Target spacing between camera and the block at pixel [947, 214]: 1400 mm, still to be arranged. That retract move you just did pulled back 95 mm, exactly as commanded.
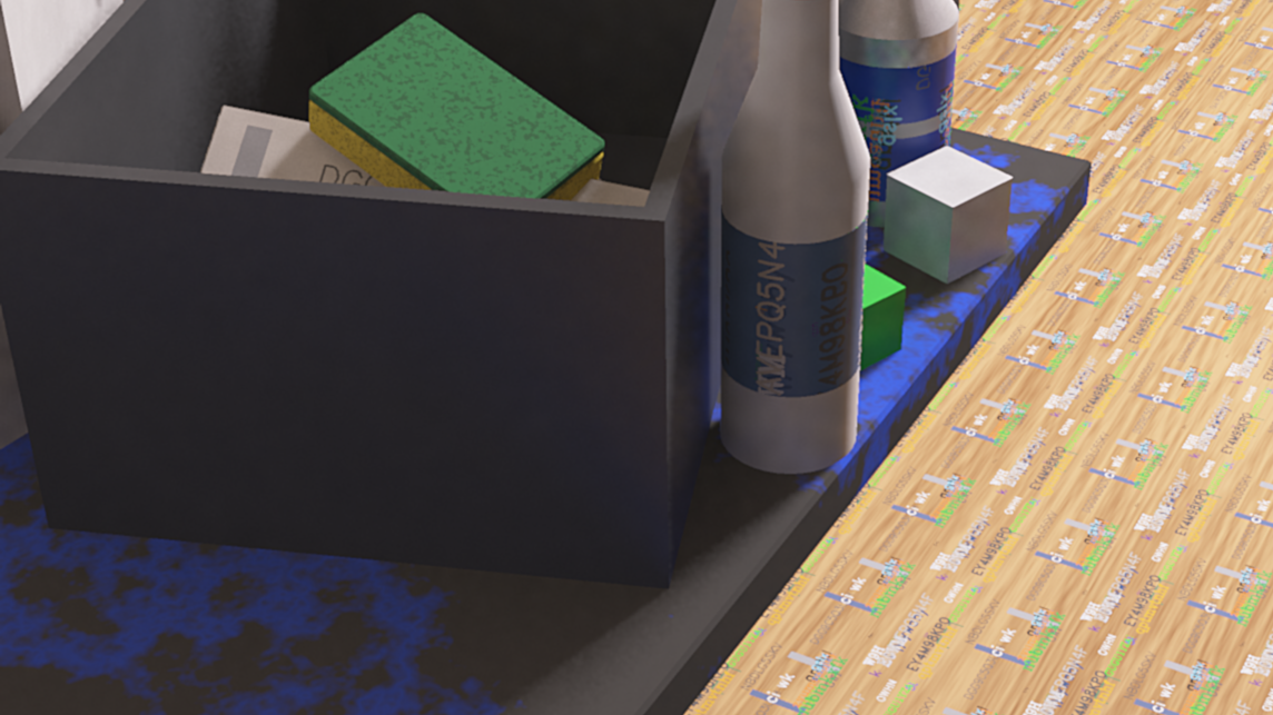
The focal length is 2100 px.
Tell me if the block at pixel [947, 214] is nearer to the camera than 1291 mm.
Yes
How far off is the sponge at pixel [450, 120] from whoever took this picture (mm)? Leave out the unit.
882
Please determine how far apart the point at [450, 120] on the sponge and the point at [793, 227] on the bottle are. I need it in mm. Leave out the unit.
157
